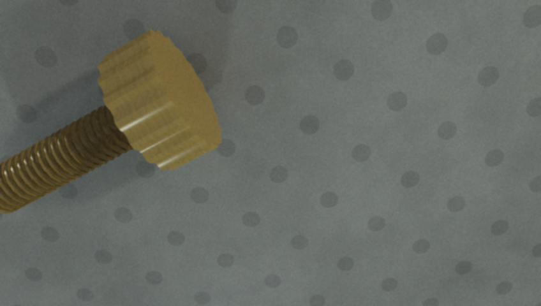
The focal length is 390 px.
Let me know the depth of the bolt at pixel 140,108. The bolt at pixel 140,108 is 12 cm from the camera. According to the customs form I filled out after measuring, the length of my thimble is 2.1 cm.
12 cm
